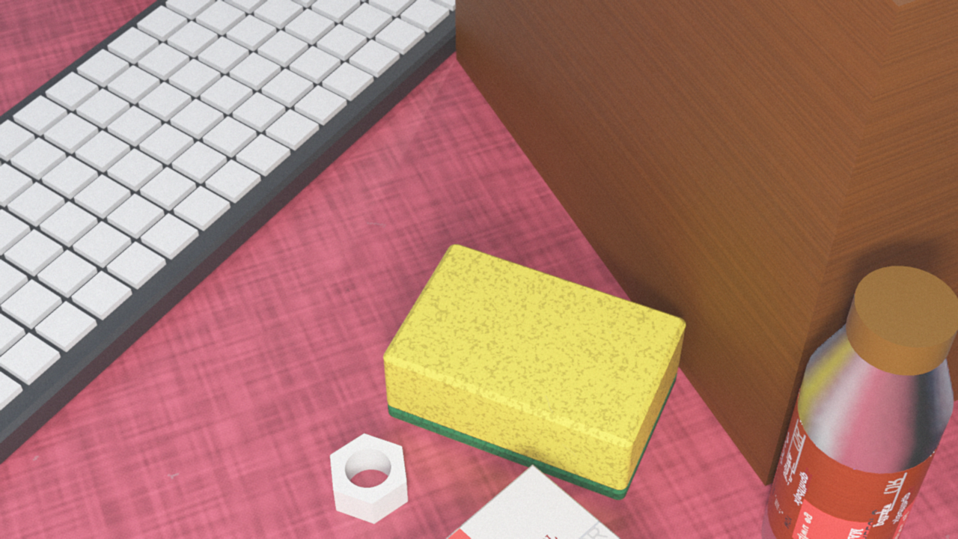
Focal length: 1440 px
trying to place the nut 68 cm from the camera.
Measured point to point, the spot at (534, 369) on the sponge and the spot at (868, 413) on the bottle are 13 cm apart.
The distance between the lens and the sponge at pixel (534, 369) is 51.1 cm.
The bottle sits 42.2 cm from the camera.
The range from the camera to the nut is 52.2 cm.
